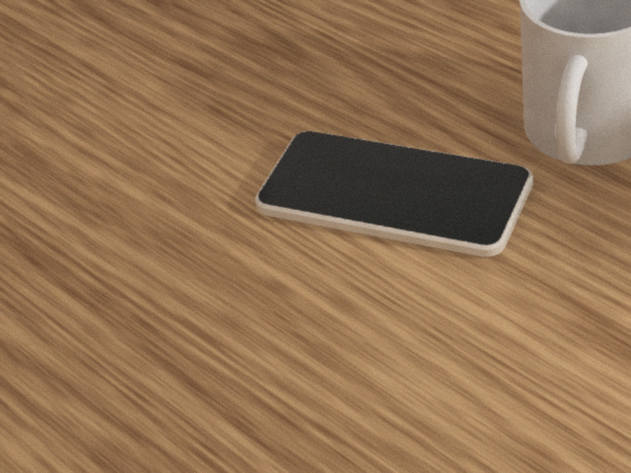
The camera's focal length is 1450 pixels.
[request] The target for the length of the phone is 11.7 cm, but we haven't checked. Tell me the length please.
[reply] 14.3 cm
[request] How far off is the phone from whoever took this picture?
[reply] 79.2 cm
